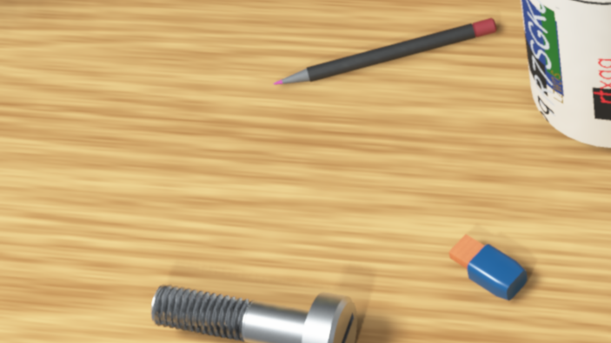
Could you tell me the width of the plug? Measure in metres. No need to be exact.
0.02 meters.
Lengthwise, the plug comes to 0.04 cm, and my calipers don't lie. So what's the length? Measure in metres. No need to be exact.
It looks closer to 0.04 meters, so I'd double-check that 0.04 cm.
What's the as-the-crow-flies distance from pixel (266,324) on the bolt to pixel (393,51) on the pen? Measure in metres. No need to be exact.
0.18 meters.
